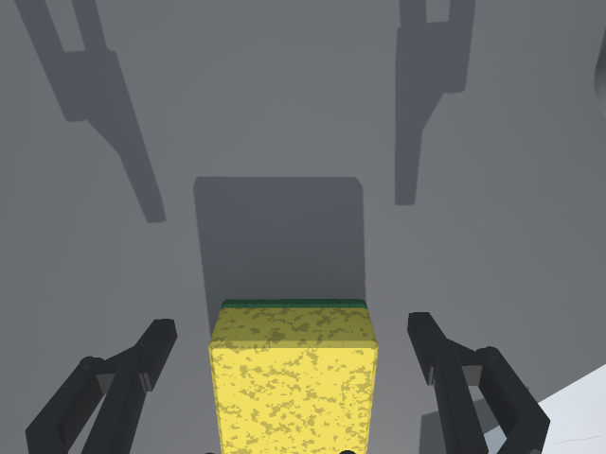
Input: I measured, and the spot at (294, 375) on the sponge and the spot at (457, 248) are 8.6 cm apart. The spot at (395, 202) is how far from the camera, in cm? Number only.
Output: 15
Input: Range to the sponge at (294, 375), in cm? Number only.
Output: 14.6
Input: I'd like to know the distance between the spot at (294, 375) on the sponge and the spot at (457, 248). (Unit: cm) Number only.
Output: 8.6
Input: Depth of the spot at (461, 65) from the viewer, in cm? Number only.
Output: 12.9
